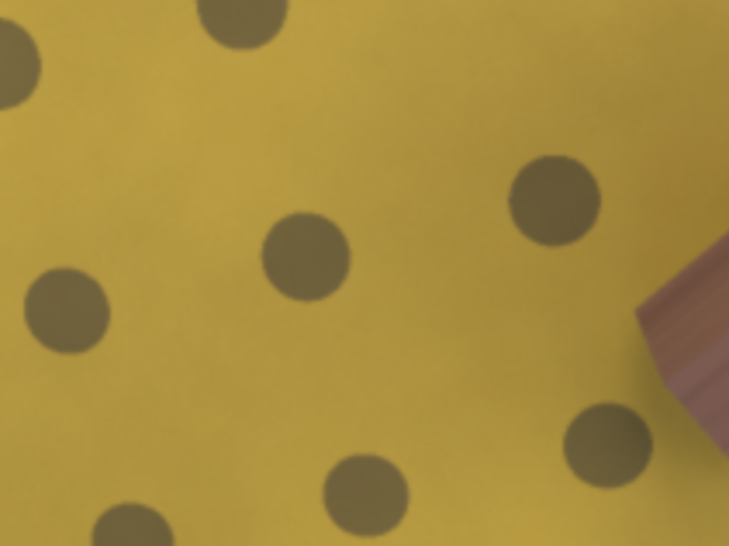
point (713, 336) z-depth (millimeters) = 143
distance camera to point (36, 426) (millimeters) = 202
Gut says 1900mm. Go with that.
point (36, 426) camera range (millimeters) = 202
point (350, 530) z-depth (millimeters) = 198
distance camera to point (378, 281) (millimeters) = 193
